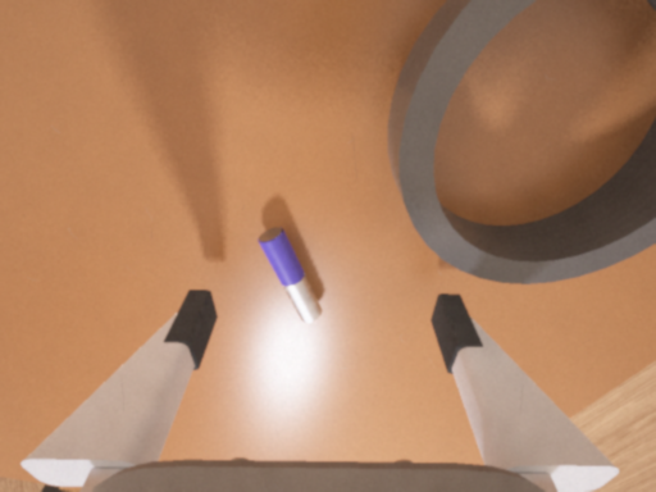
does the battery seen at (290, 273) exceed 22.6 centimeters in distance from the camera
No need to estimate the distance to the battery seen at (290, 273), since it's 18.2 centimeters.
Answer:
no
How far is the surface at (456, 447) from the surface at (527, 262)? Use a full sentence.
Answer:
The 3D distance between the surface at (456, 447) and the surface at (527, 262) comes to 23.8 centimeters.
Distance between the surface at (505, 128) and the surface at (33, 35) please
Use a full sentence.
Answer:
From the surface at (505, 128) to the surface at (33, 35) it is 20.4 centimeters.
